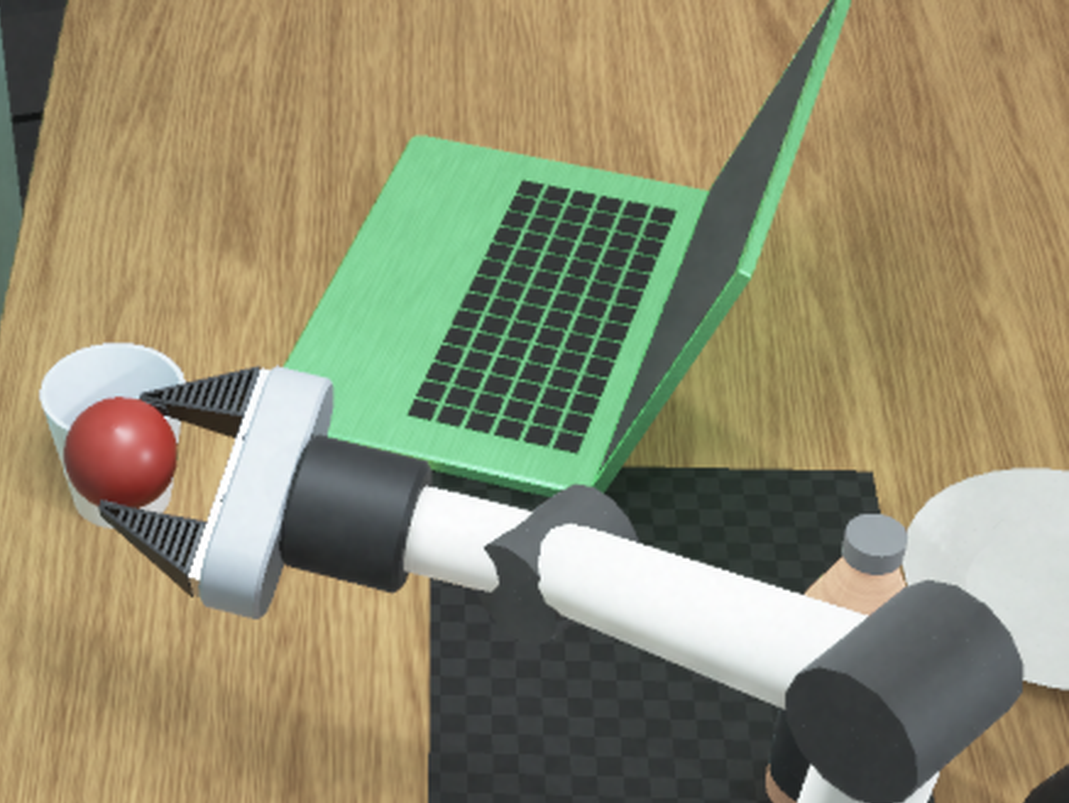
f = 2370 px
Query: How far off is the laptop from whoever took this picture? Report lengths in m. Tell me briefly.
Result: Approximately 1.573 meters.
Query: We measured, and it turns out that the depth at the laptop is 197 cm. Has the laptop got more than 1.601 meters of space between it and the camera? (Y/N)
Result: Y
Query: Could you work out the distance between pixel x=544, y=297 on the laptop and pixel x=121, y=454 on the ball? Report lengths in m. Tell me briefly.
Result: I get 0.641 meters.
